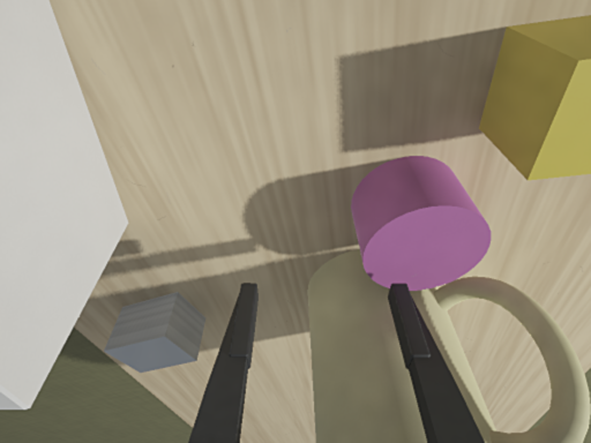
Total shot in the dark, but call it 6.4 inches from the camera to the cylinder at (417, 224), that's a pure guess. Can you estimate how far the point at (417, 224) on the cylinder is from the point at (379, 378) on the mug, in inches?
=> Roughly 2.3 inches.
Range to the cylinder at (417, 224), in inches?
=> Roughly 4.5 inches.
